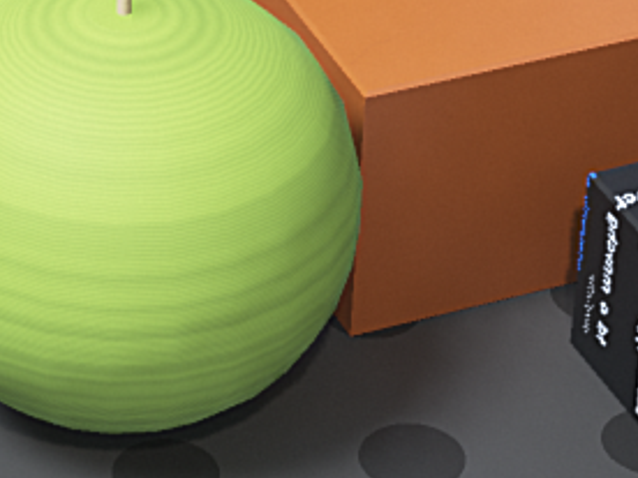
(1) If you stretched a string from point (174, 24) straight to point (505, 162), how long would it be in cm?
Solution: 7.8cm
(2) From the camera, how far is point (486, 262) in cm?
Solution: 66.9cm
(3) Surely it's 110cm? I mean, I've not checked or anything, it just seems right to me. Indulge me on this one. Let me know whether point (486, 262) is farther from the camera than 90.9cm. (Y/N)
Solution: N
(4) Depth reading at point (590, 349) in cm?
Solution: 66cm
